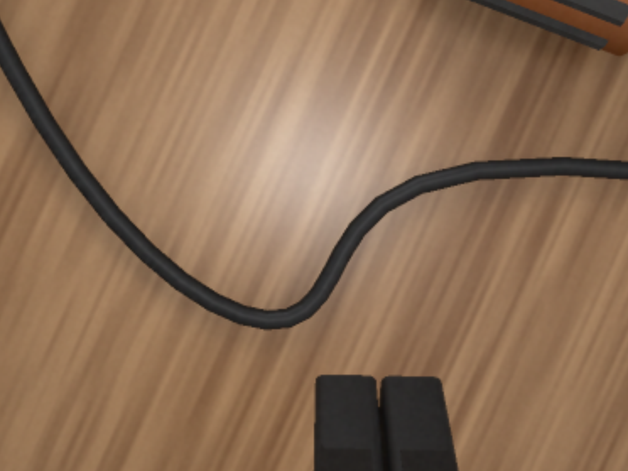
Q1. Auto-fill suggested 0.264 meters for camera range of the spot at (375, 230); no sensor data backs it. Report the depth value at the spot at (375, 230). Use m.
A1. ~0.204 meters

